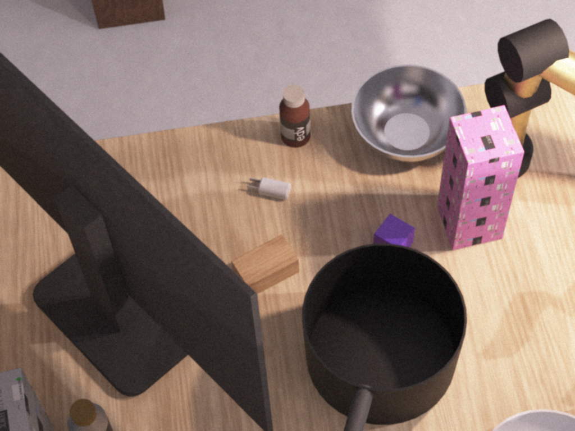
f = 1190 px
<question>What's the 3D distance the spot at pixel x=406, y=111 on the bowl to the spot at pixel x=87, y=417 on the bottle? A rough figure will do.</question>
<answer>0.65 metres</answer>
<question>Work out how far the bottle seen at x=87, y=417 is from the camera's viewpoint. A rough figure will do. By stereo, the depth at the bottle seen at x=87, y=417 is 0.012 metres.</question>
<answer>It looks closer to 1.39 metres, so I'd double-check that 0.012 metres.</answer>
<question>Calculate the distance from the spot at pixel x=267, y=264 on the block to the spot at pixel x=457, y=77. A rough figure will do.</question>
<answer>1.41 metres</answer>
